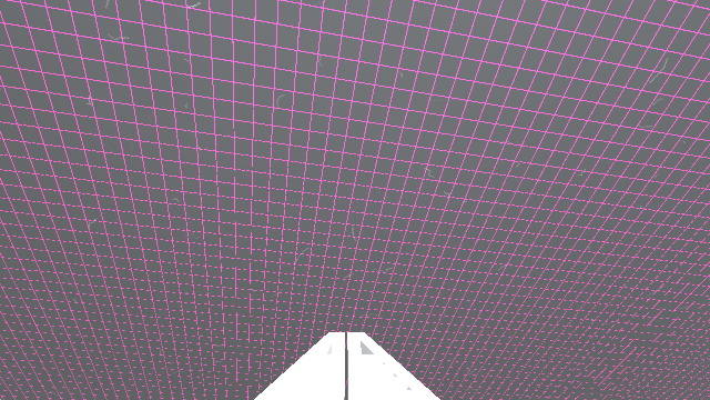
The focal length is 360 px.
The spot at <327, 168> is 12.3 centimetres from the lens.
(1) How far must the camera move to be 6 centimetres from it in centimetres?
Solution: That would be 6.3 centimetres.
